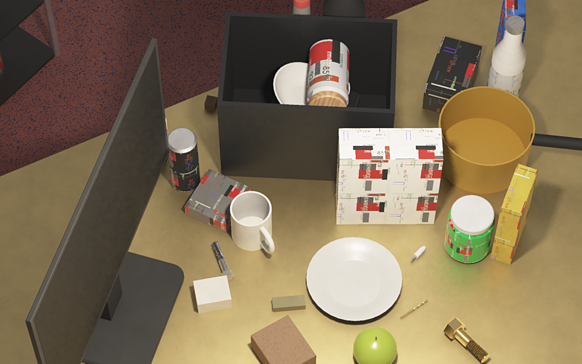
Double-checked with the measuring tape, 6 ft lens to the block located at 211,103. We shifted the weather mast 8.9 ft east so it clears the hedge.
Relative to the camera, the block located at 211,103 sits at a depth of 6 ft.
